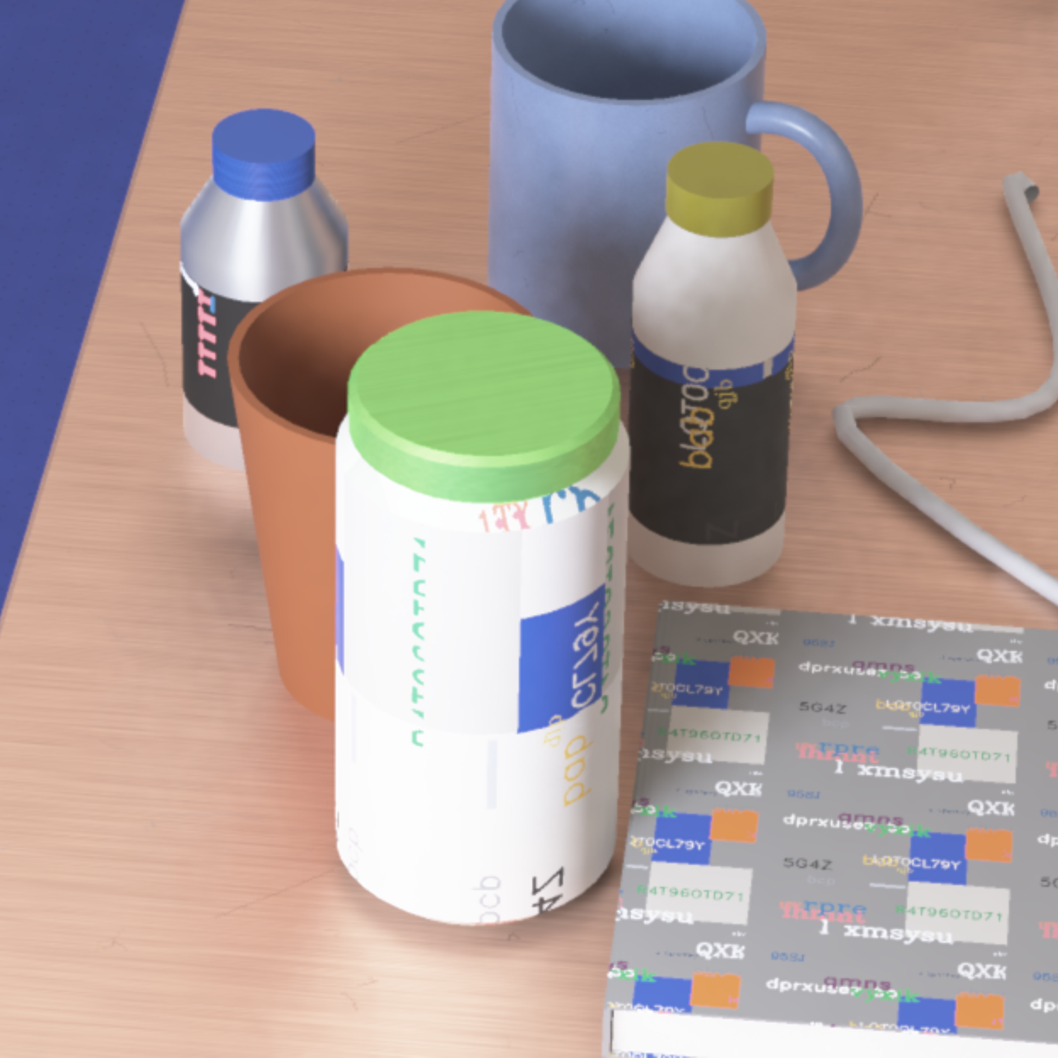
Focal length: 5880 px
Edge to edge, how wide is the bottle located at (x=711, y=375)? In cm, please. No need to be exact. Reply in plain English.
The bottle located at (x=711, y=375) has a width of 5 cm.
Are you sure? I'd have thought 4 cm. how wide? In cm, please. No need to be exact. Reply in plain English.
Width-wise, the bottle located at (x=711, y=375) comes in at 5 cm.
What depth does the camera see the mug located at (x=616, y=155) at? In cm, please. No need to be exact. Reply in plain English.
The range from the camera to the mug located at (x=616, y=155) is 174 cm.
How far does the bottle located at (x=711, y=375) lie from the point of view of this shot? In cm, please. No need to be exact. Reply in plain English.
The bottle located at (x=711, y=375) has a depth from the camera of 165 cm.
